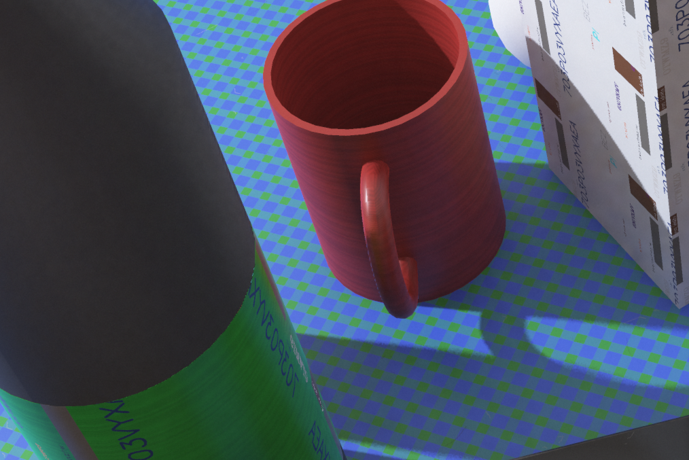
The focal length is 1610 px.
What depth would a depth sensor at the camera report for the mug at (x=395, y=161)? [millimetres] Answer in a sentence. Its depth is about 570 mm.
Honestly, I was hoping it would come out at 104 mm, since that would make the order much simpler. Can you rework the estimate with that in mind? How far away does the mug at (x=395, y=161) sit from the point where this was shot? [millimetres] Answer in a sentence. It's roughly 570 mm from the lens.
